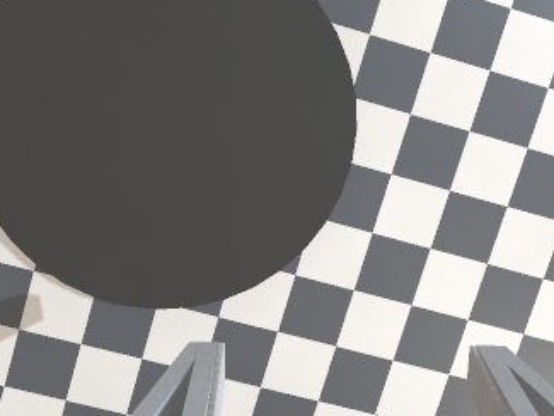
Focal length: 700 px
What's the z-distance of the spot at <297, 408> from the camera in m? Roughly 0.195 m from the viewpoint.
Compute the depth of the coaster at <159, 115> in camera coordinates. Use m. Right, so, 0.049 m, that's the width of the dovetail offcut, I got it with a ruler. Around 0.167 m.
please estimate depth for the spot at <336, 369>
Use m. Around 0.193 m.
